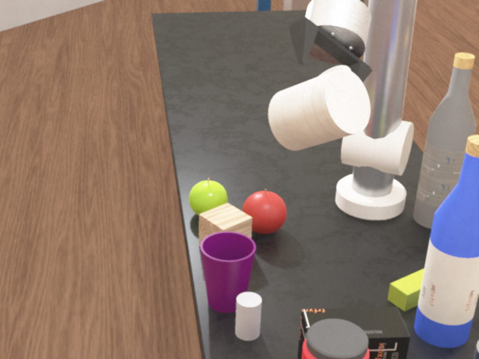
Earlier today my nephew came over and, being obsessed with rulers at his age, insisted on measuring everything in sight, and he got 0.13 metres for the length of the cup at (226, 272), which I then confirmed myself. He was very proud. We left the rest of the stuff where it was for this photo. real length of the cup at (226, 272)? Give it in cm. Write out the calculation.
Actual size ≈ 13.0 cm, as given
No estimate is needed, so the answer is 13.0 cm.
